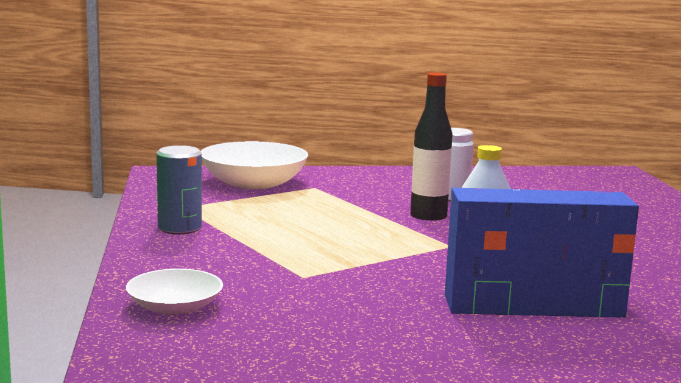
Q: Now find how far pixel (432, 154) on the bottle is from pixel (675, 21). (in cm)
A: 301 centimetres
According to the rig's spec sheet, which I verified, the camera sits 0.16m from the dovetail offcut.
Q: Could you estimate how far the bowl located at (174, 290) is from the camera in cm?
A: 118.4 centimetres
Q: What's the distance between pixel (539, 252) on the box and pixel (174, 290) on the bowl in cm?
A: 44.9 centimetres
